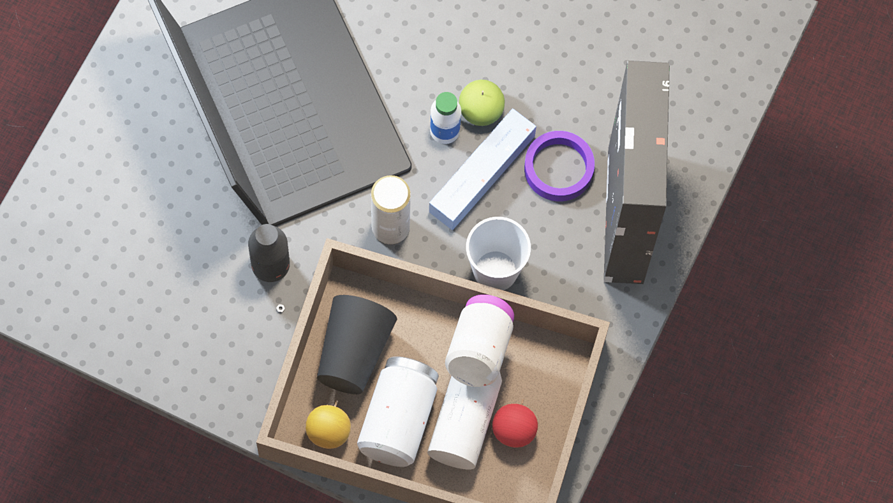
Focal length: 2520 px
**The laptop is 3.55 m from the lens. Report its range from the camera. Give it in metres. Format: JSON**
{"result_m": 3.55}

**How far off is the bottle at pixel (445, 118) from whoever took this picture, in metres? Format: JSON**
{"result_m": 3.47}

